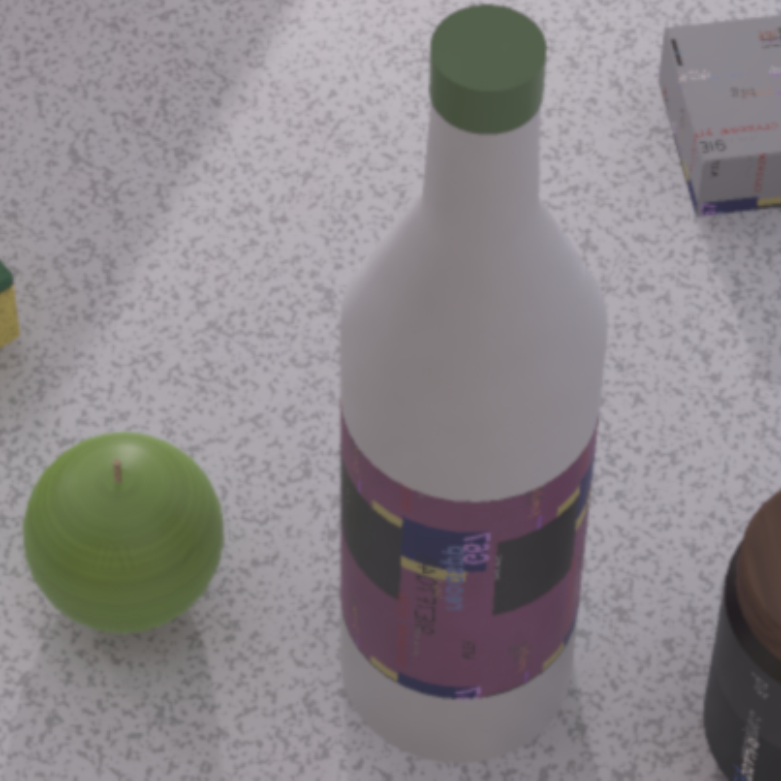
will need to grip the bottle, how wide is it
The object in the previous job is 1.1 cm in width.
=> About 7.3 cm across.
